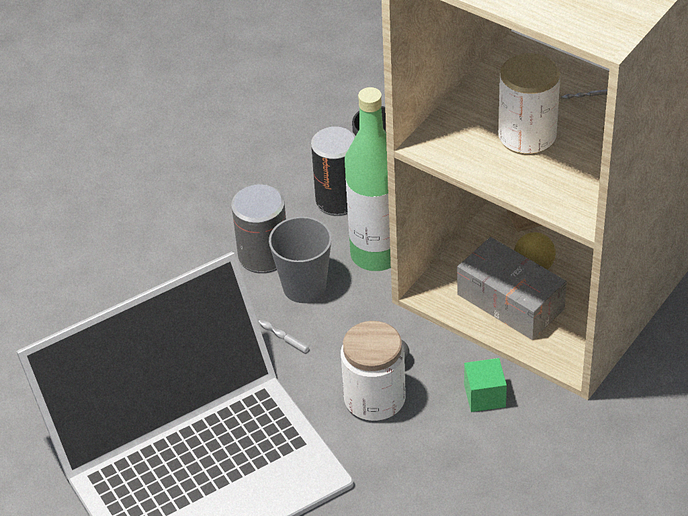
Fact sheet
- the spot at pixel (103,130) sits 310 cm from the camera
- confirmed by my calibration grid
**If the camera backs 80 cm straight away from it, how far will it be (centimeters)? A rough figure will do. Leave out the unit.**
390

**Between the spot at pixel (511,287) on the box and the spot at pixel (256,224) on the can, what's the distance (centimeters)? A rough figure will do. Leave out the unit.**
41

